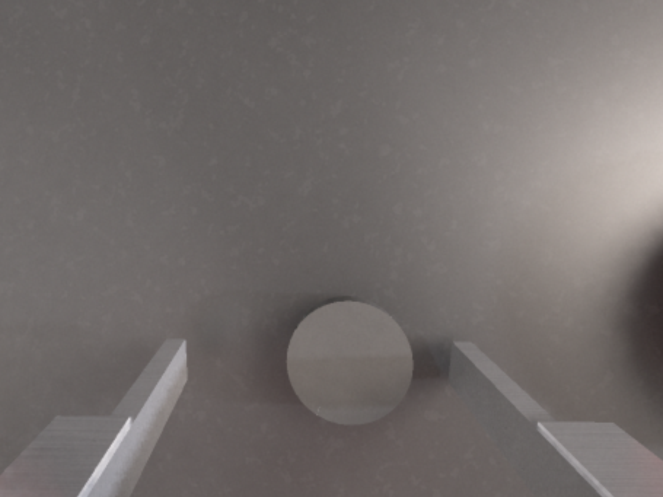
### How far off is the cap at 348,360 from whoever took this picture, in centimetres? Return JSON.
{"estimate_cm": 12.5}

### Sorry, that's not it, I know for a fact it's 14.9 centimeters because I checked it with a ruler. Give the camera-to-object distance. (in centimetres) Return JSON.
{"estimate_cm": 14.9}

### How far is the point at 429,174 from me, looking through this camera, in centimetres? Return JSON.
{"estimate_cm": 16.8}

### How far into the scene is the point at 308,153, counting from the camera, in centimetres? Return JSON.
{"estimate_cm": 16.8}

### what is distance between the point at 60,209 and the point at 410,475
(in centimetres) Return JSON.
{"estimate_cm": 19.3}

